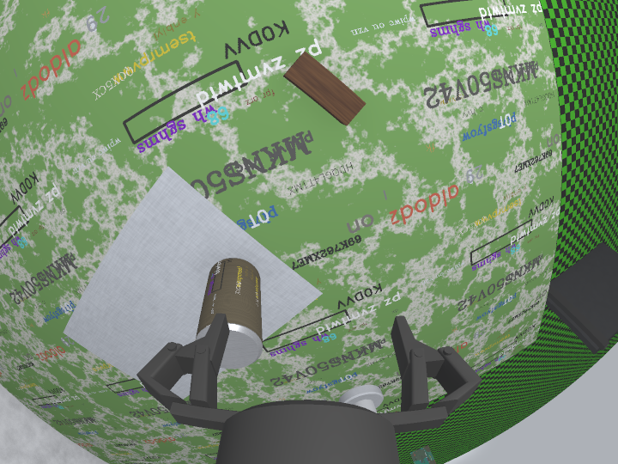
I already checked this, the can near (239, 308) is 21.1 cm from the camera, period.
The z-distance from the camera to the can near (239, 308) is 21.1 cm.
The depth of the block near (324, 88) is 20.3 cm.
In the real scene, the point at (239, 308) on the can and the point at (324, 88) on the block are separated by 17.1 cm, point to point.
